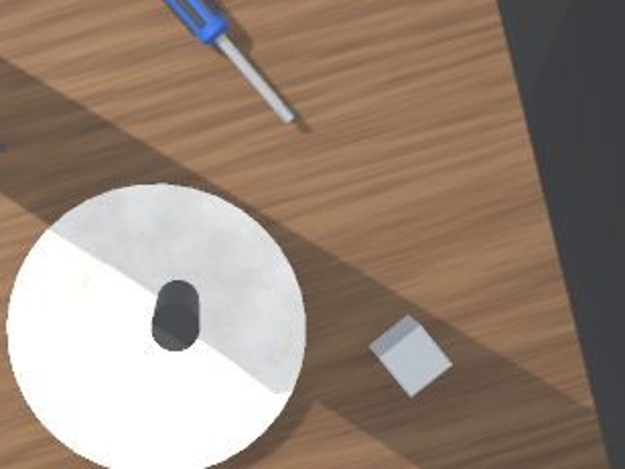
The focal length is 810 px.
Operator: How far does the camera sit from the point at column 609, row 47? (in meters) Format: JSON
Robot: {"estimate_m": 0.921}
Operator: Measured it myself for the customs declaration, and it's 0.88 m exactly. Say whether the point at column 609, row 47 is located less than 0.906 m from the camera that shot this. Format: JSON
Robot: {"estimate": true}
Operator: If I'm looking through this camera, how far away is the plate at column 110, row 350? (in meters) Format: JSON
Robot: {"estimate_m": 0.47}
